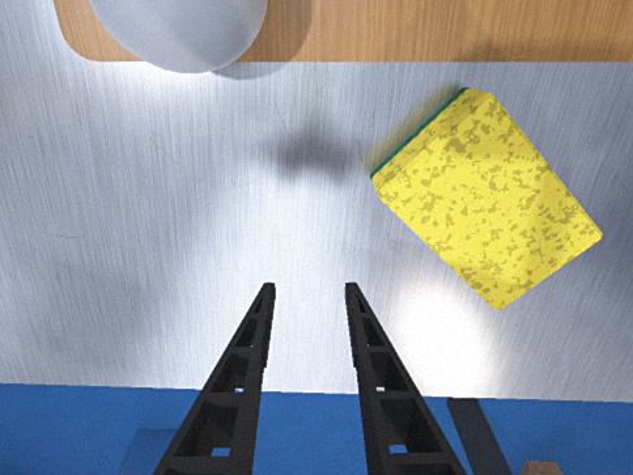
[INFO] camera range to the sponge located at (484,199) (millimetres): 188
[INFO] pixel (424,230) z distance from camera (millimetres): 195
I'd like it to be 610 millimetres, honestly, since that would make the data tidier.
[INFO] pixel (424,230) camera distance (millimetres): 195
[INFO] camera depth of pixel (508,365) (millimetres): 283
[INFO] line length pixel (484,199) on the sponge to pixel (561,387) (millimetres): 202
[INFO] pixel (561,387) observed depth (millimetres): 295
